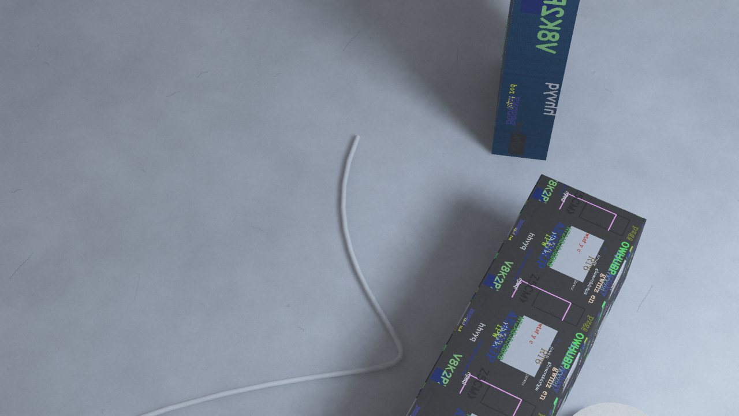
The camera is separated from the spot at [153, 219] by 79.8 centimetres.
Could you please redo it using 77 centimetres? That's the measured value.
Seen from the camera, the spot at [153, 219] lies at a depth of 77 centimetres.
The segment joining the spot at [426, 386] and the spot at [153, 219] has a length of 22.2 centimetres.
